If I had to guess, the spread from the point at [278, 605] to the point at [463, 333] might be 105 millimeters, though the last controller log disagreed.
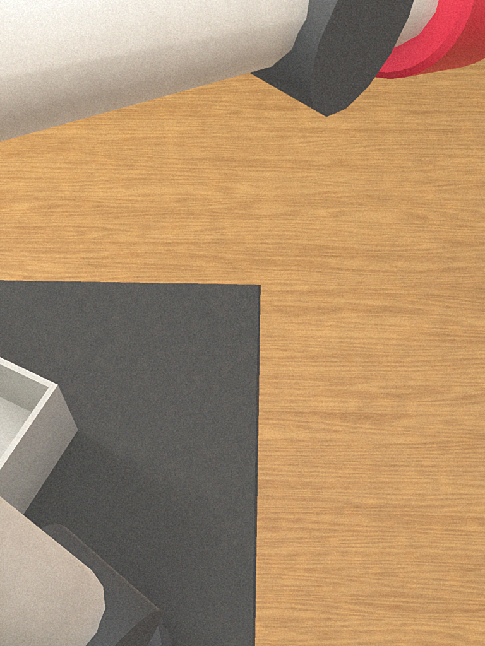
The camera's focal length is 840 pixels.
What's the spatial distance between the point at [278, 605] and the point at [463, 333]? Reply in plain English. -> Going straight from the point at [278, 605] to the point at [463, 333] covers 671 millimeters.
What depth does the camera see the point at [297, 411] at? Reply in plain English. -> Along the camera's viewing axis, the point at [297, 411] is 1645 millimeters out.
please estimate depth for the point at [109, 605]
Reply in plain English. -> The point at [109, 605] is at a depth of 395 millimeters.
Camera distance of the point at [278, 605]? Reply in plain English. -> The camera is separated from the point at [278, 605] by 1460 millimeters.
